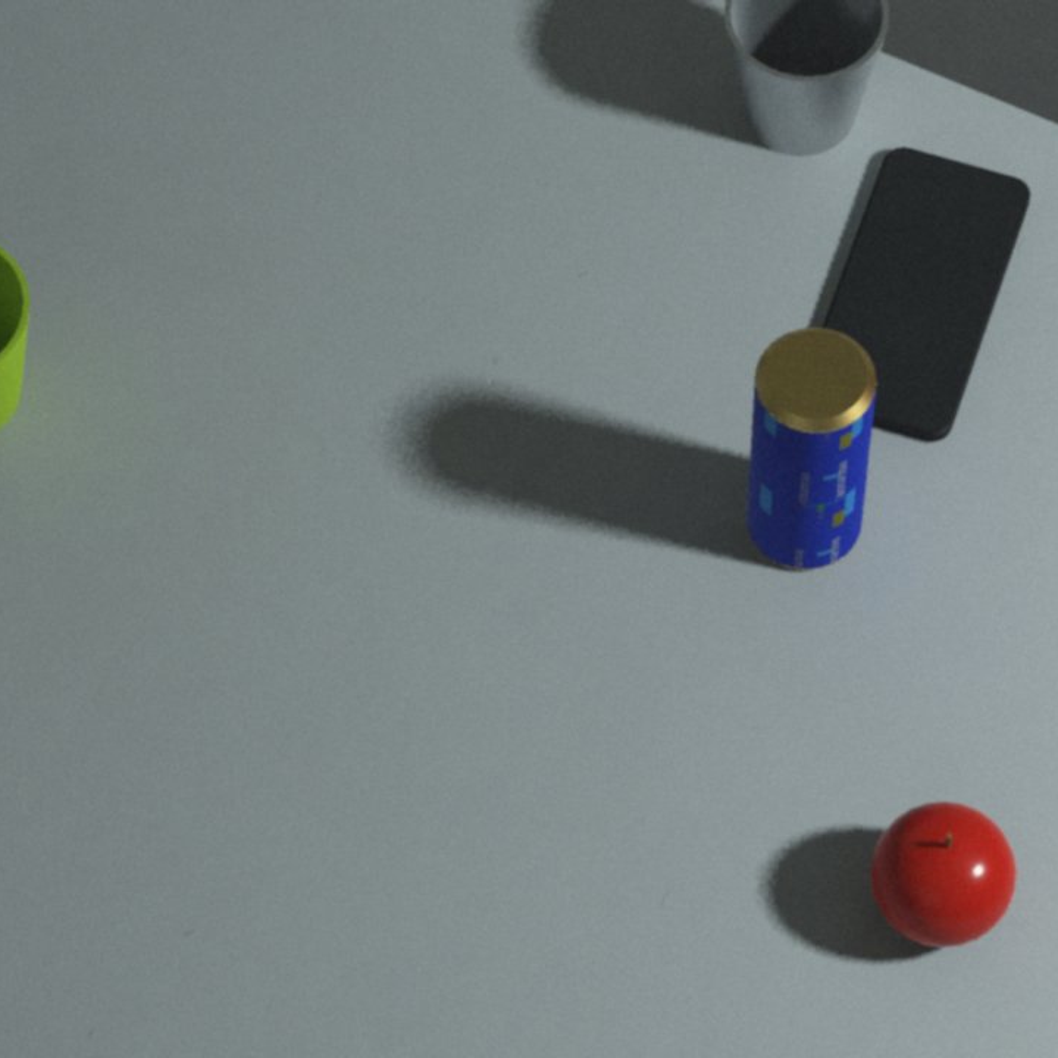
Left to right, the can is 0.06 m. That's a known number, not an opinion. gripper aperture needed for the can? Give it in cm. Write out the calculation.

Actual size = 6.0 cm (your figure)
So the width is 6.0 cm.
